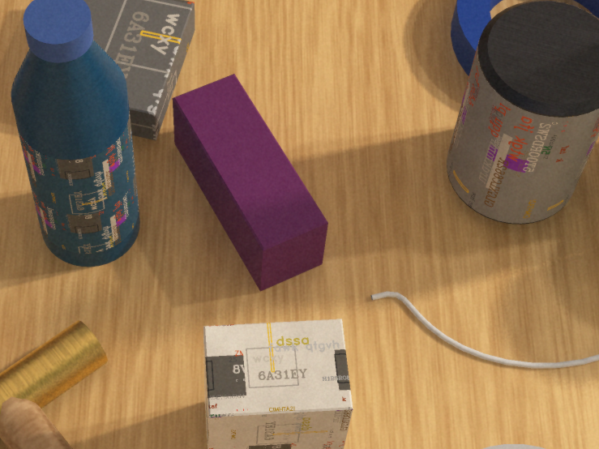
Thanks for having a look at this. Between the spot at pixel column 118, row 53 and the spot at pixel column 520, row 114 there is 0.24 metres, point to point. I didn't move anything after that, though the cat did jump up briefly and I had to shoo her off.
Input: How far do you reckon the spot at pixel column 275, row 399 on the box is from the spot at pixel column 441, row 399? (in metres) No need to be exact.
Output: ~0.13 metres.
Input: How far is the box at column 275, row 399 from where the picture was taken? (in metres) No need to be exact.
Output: ~0.57 metres.
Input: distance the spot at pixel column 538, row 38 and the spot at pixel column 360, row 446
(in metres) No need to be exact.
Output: ~0.22 metres.
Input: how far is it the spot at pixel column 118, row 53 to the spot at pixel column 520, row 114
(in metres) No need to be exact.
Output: 0.24 metres.
